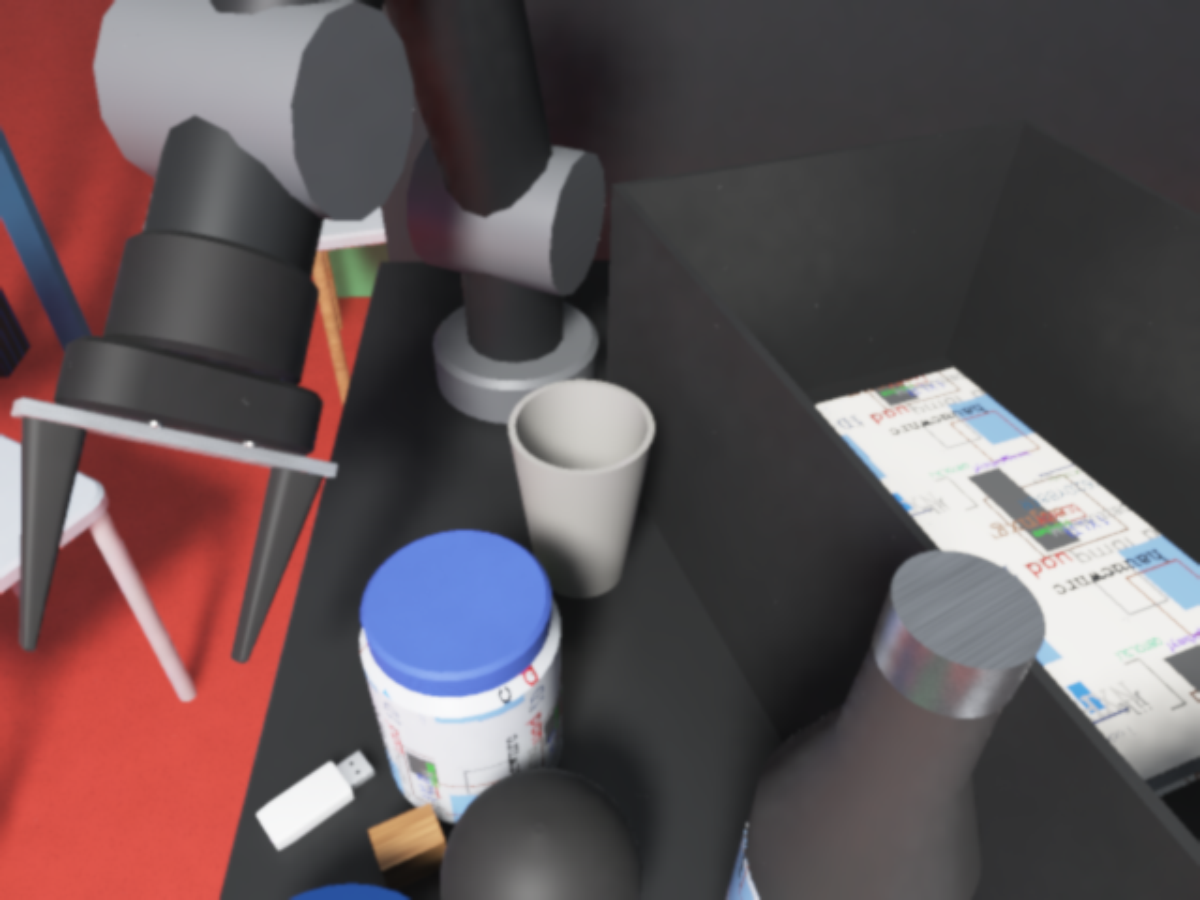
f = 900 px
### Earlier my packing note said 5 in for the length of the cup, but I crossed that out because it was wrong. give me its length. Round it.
Roughly 4 in.

